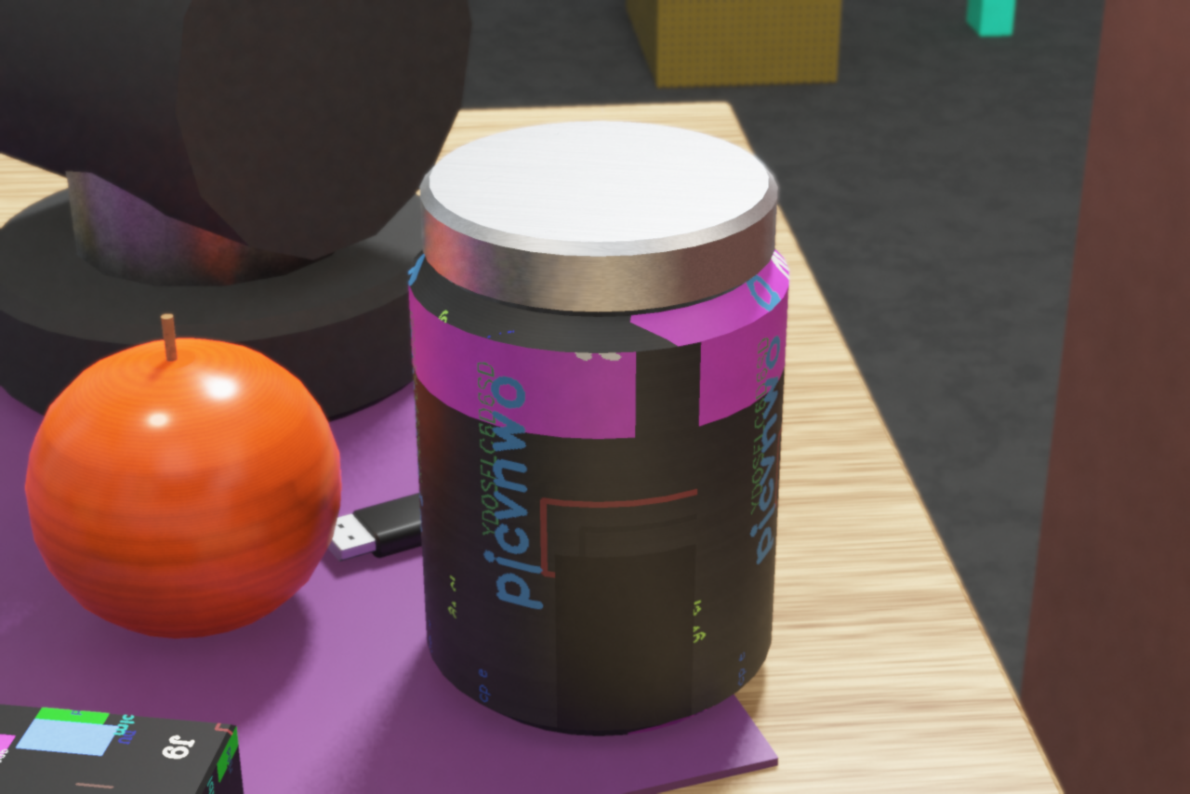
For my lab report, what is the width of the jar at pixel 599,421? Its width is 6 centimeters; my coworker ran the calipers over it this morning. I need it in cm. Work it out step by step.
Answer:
Real span ≈ 6.0 cm, as given
No estimate is needed, so the answer is 6.0 cm.
